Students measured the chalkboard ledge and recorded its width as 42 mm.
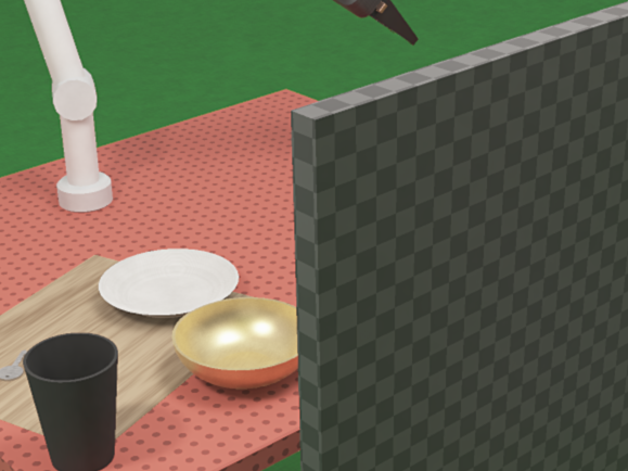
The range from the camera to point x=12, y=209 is 1723 mm.
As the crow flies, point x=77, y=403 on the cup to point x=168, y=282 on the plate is 399 mm.
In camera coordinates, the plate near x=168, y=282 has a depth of 1512 mm.
